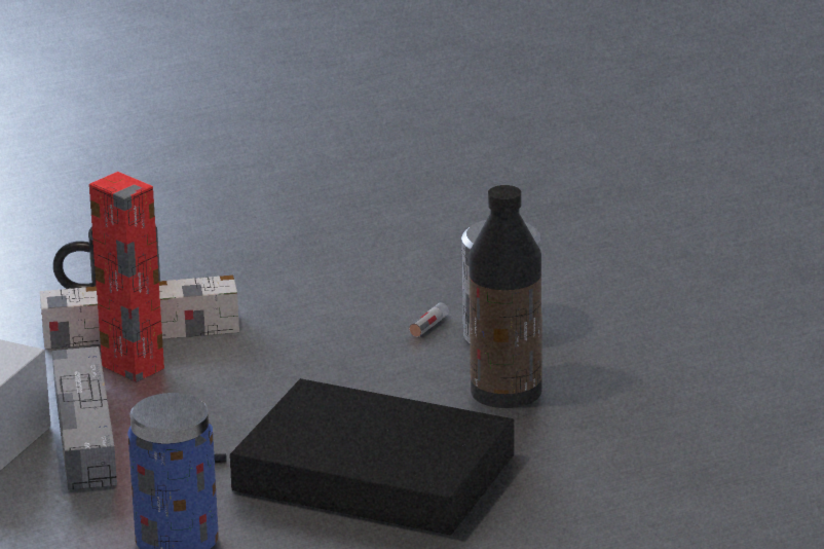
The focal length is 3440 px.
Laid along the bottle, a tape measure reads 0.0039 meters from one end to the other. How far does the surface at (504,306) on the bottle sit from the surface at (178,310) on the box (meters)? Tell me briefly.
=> Around 0.35 meters, point to point.
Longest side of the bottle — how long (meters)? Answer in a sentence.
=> 0.0039 meters can't be right. It looks like about 0.21 meters.
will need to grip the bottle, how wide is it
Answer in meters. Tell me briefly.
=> 0.06 meters wide.
